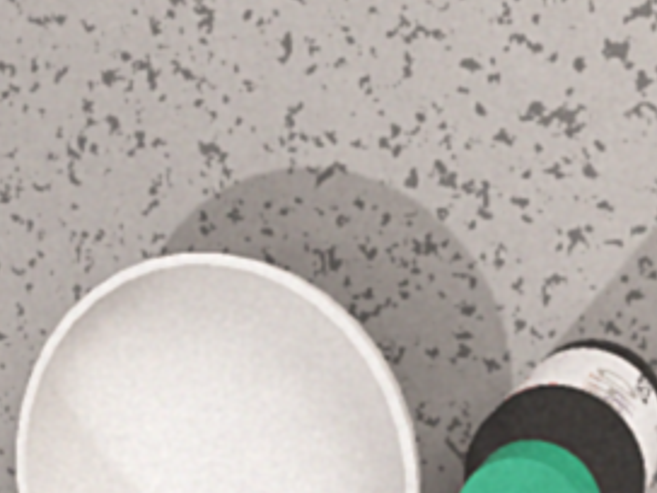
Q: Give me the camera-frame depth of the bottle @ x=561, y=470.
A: 23 cm
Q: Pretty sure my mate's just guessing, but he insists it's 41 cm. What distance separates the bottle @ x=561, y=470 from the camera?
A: 23 cm
